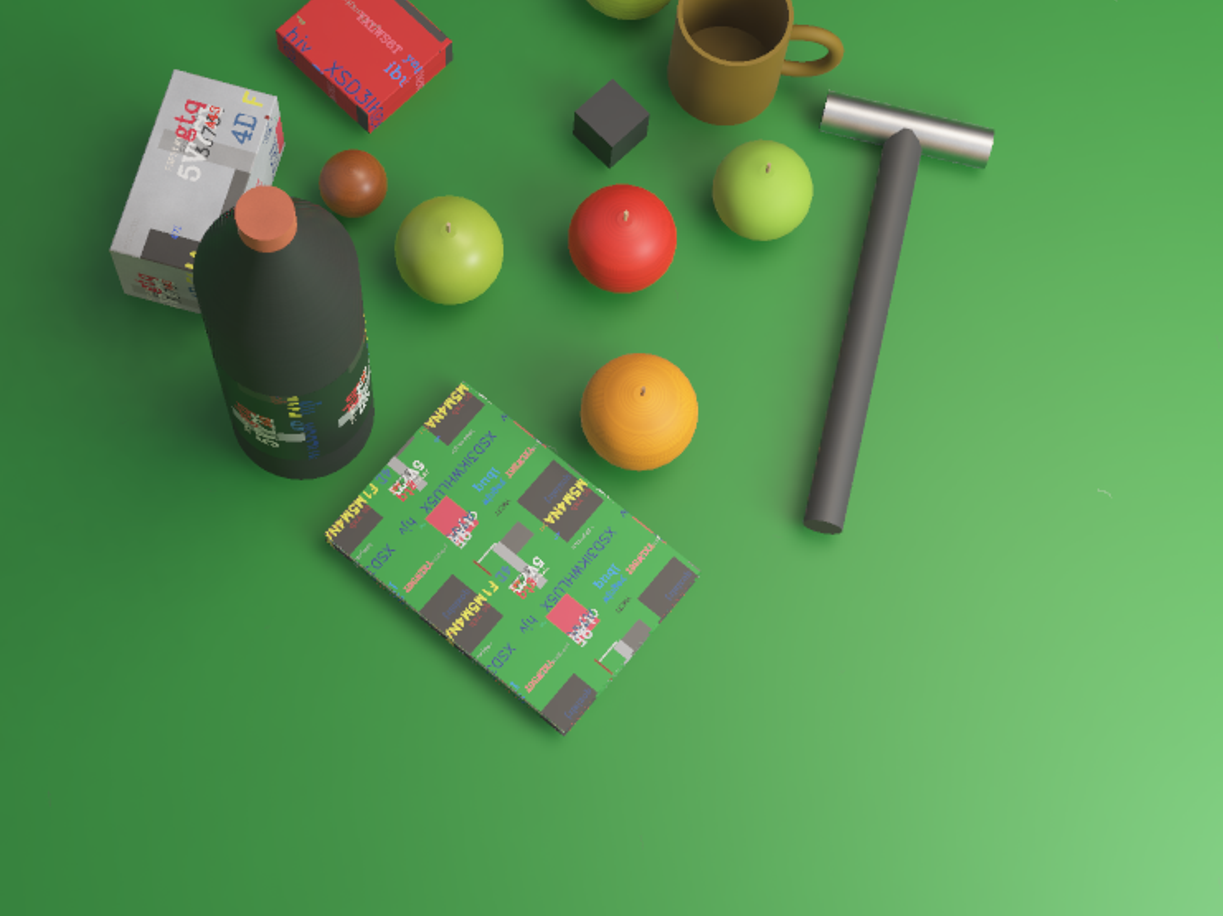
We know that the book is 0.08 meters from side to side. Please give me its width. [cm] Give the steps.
Real span = 8.0 cm (given)
No estimate is needed, so the answer is 8.0 cm.
